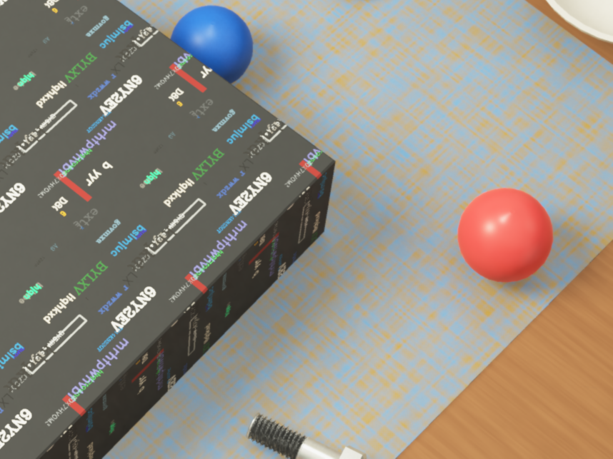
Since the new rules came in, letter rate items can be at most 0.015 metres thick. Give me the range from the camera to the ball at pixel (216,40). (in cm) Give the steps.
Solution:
Physical size: about 3.5 cm
Edges: (186, 14), (250, 61)
Size in the image = sqrt((250 - 186)^2 + (61 - 14)^2) = 79 px
Focal length: about 2110 px
Depth = focal length * physical size / size in the image = 2110 * 3.5 / 79 = 93.5 cm
